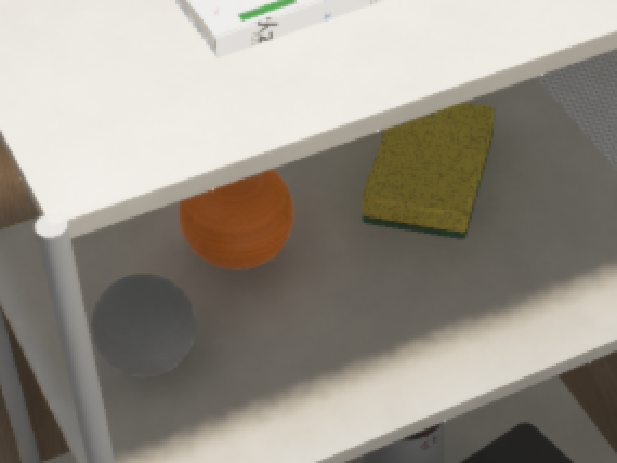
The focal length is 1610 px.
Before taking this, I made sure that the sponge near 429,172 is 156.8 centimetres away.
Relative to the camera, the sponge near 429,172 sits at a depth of 156.8 centimetres.
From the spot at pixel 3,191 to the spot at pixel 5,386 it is 51.6 centimetres.
